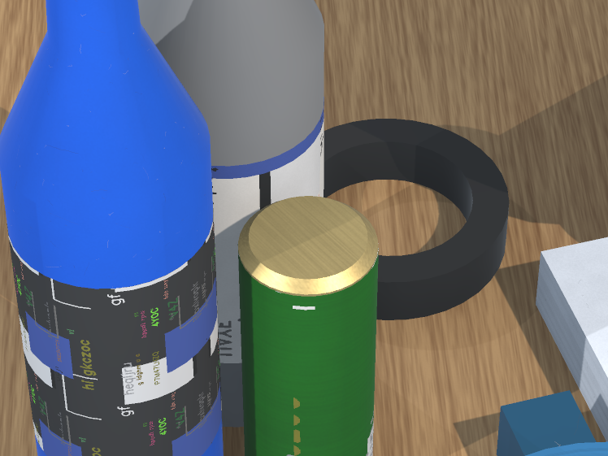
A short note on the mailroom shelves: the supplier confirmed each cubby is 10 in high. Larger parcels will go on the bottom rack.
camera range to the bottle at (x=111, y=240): 31 in.
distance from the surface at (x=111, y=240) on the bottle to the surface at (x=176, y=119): 2 in.
